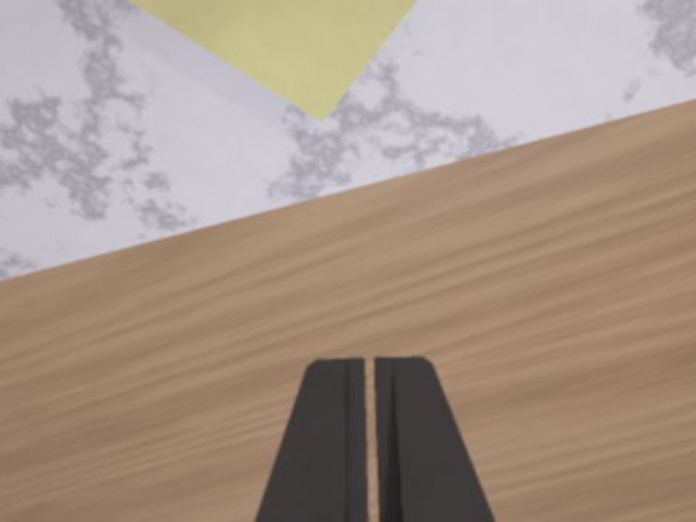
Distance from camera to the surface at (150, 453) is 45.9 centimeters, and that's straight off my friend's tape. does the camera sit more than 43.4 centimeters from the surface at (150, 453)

yes

